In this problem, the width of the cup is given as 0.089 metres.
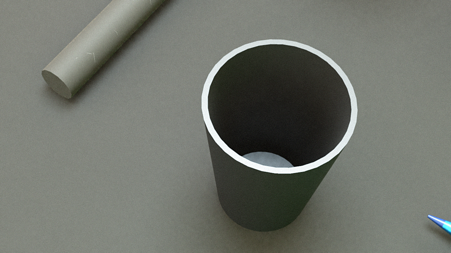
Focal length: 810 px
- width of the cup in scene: 0.089 metres
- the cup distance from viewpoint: 0.573 metres
